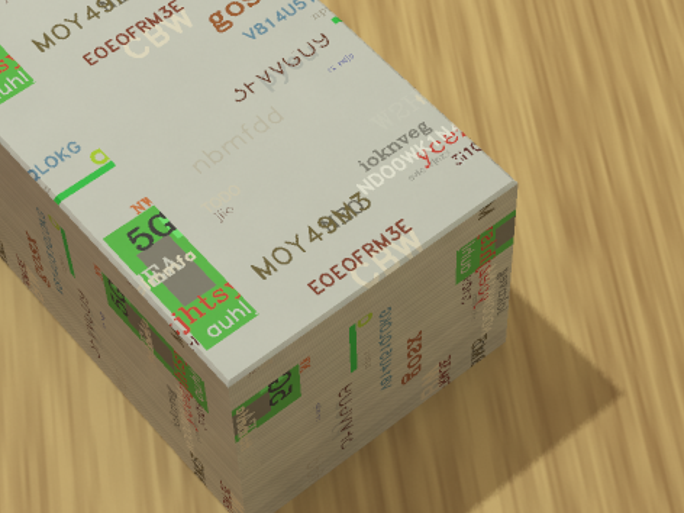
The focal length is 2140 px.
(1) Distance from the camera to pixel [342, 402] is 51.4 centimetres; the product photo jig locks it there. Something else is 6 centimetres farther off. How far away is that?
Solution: 57.4 centimetres
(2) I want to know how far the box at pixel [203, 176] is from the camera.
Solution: 50 centimetres
